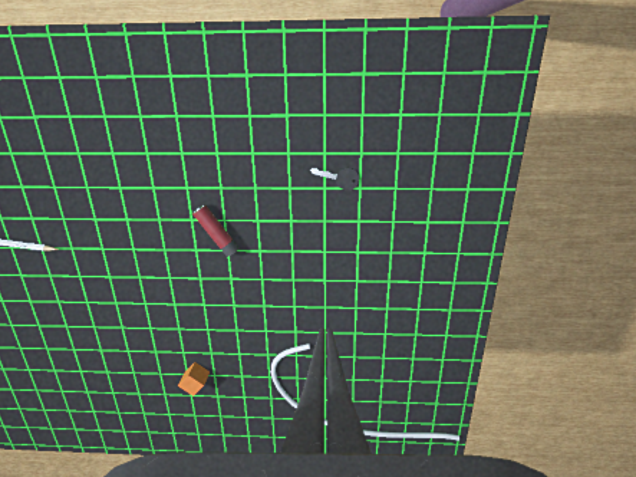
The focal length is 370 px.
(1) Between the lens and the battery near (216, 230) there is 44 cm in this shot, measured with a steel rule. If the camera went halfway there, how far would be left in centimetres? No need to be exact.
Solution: 22 cm
